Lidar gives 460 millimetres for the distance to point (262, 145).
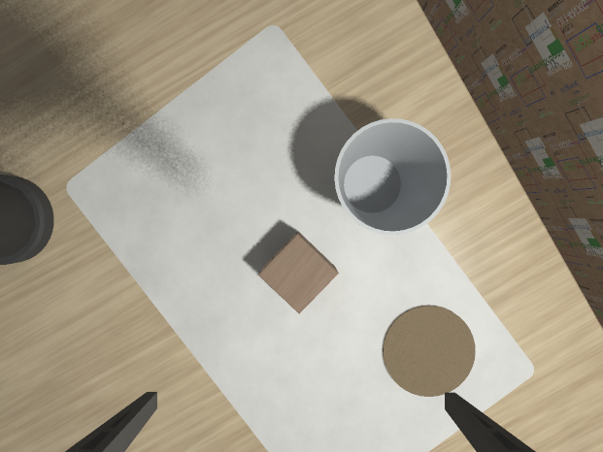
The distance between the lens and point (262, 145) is 460 millimetres.
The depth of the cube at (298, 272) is 412 millimetres.
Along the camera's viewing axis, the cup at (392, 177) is 457 millimetres out.
